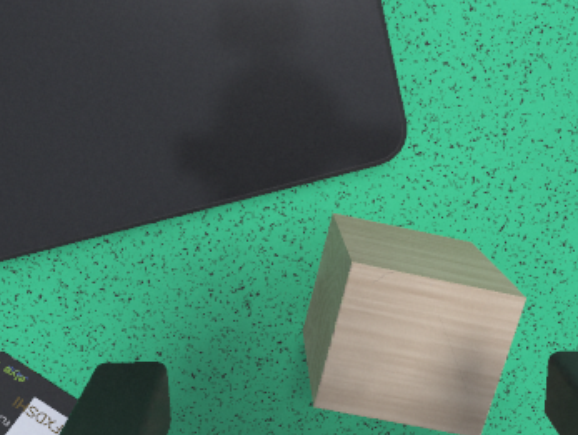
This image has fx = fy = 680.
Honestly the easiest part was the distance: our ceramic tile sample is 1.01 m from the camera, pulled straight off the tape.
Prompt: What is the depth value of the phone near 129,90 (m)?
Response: 0.191 m.

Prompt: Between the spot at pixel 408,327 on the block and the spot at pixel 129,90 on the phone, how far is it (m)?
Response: 0.1 m.

